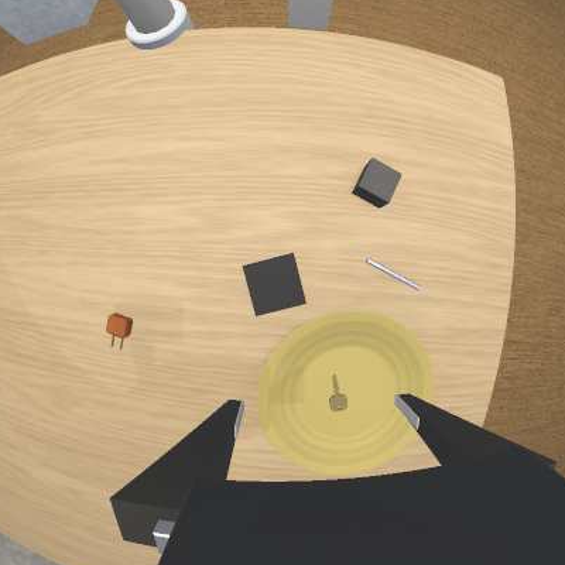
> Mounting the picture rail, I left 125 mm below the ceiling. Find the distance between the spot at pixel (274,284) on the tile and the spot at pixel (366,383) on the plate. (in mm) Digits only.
158
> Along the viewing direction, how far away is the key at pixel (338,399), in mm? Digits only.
354
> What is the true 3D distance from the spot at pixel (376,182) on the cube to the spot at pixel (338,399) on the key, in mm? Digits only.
243
